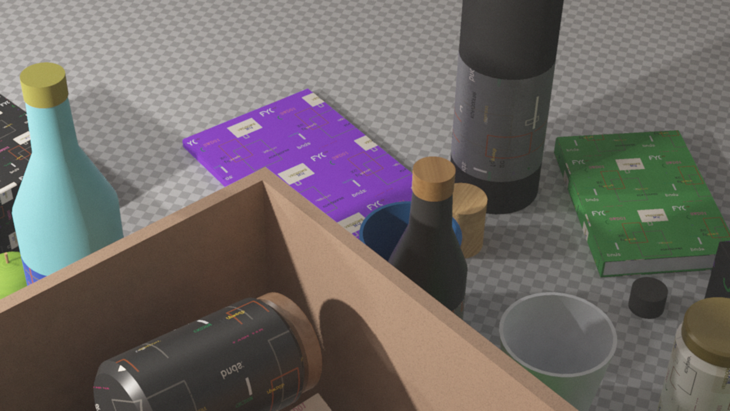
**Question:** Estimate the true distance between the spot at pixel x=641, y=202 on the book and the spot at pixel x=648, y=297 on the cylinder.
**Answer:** around 13.1 centimetres

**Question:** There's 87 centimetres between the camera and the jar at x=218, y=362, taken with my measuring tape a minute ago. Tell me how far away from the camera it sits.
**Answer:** 87 centimetres

